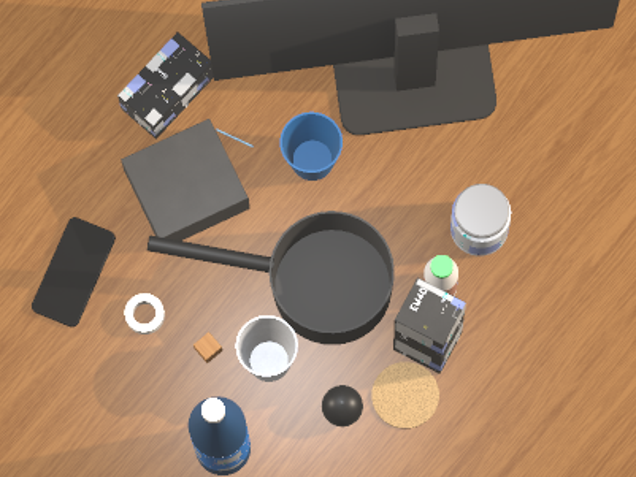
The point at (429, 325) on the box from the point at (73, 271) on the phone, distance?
0.54 m
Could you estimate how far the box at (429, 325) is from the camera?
4.43 m
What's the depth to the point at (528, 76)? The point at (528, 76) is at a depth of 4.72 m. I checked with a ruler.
4.72 m
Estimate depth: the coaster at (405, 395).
4.62 m
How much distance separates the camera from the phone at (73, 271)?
4.66 m
